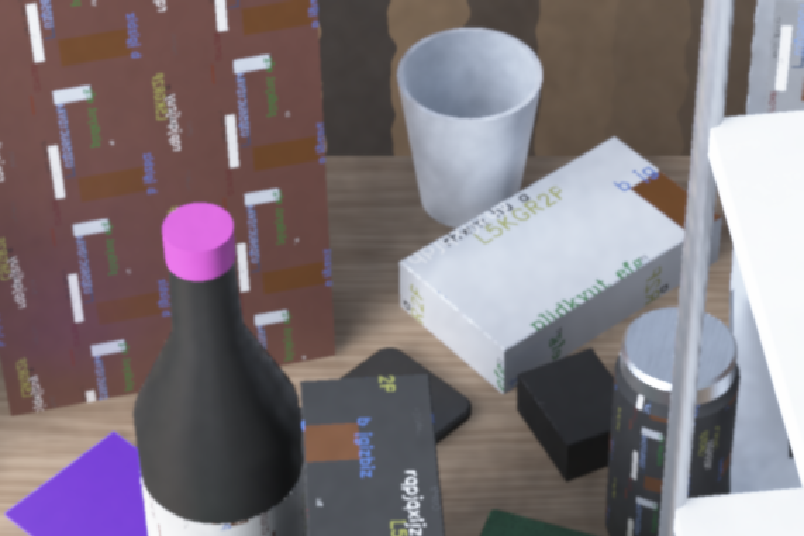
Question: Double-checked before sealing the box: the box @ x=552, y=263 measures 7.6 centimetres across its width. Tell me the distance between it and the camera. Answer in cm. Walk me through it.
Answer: Physical span ≈ 7.6 cm (from the question)
Opposite edges: (512, 197), (598, 334)
Span in the image = √((598 - 512)² + (334 - 197)²) = 162 px
Focal length ≈ 2590 px
Depth = focal length · physical span / span in the image = 2590 · 7.6 / 162 = 121.5 cm
